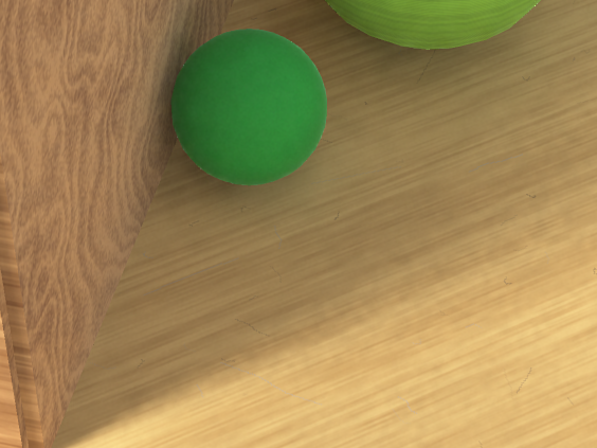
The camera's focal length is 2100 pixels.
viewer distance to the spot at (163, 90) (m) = 0.571
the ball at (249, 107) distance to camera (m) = 0.554
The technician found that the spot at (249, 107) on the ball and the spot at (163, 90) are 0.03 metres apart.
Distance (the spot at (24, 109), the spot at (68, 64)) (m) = 0.029
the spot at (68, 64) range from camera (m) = 0.481
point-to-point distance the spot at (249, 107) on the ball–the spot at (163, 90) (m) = 0.03
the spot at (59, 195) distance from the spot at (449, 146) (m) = 0.145
